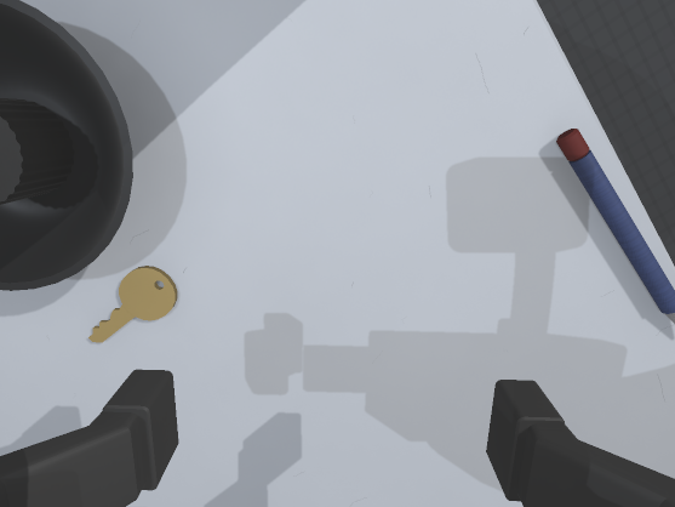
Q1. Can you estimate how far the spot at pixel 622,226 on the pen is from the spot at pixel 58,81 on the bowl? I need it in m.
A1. Approx. 0.22 meters

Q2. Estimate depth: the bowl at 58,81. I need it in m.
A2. Approx. 0.173 meters

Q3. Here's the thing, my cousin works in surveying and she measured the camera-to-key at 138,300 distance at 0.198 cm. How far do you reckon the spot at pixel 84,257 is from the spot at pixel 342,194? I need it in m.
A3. Approx. 0.098 meters

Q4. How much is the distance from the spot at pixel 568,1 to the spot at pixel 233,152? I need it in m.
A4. Approx. 0.816 meters

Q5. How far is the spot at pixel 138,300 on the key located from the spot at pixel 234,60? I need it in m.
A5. Approx. 0.104 meters

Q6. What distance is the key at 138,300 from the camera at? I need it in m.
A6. Roughly 0.198 meters. The 0.198 cm figure must have the wrong number or unit.

